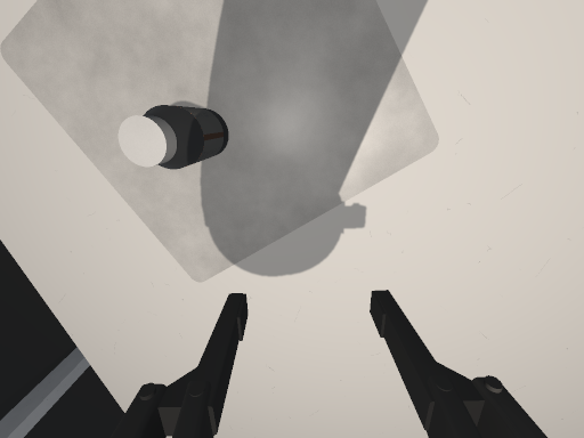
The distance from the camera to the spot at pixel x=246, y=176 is 26.7 cm.
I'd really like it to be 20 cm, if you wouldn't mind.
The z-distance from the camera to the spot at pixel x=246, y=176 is 26.7 cm.
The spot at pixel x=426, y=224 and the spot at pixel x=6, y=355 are 265.1 cm apart.
